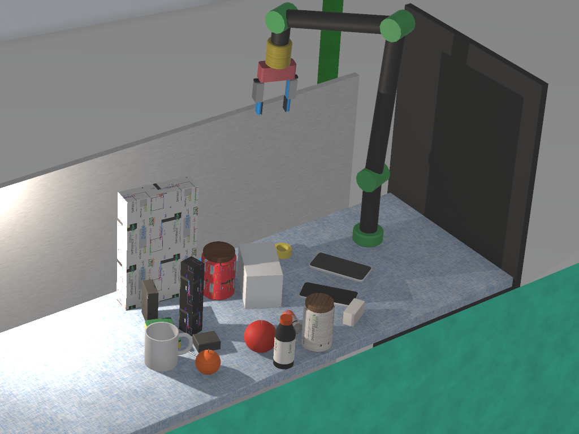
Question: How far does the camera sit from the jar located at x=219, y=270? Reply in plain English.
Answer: Measured from the camera, the jar located at x=219, y=270 is 4.92 meters away.

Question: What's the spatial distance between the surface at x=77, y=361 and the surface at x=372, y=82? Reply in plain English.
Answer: The surface at x=77, y=361 and the surface at x=372, y=82 are 3.39 meters apart.

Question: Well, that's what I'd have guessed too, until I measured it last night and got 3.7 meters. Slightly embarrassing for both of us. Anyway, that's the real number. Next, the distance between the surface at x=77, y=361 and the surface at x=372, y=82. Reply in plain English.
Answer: Measured in 3D, the distance from the surface at x=77, y=361 to the surface at x=372, y=82 is 3.7 meters.

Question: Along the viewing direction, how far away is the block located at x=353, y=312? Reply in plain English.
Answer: The distance between the lens and the block located at x=353, y=312 is 5.34 meters.

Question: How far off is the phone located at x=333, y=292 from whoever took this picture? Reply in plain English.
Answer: The phone located at x=333, y=292 is at a depth of 5.47 meters.

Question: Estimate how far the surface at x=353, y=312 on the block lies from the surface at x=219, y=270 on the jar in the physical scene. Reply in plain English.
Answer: The straight-line distance between the surface at x=219, y=270 on the jar and the surface at x=353, y=312 on the block is 0.38 meters.

